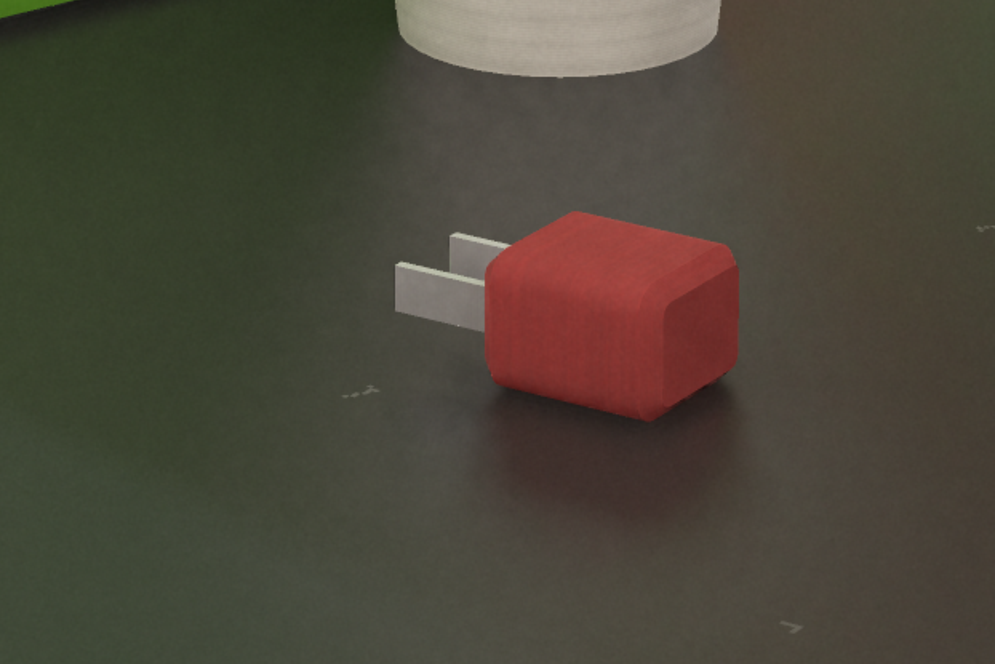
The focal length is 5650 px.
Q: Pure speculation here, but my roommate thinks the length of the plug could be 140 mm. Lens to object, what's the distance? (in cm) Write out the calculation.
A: True size ≈ 4.6 cm
Endpoints: (394, 267), (739, 344)
Size in pixels = sqrt((739 - 394)^2 + (344 - 267)^2) = 353 px
Depth = focal length * true size / size in pixels = 5650 * 4.6 / 353 = 73.6 cm
